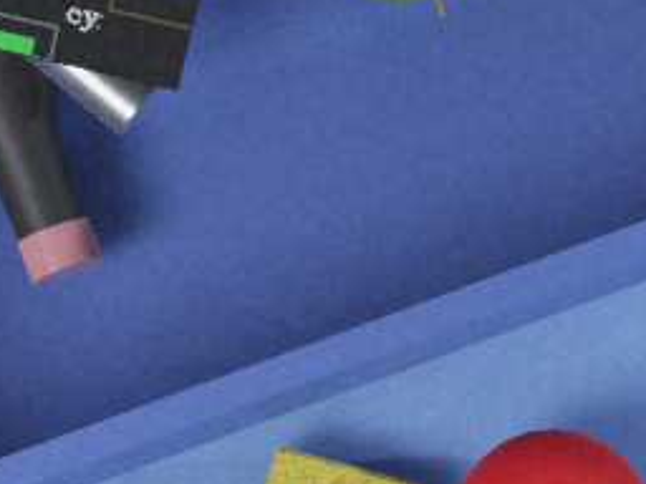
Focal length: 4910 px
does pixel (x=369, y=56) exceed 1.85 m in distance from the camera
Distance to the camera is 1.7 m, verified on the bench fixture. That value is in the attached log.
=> no
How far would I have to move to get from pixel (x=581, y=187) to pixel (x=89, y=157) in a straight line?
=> about 0.17 m
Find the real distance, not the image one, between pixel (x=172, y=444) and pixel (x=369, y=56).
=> about 0.16 m
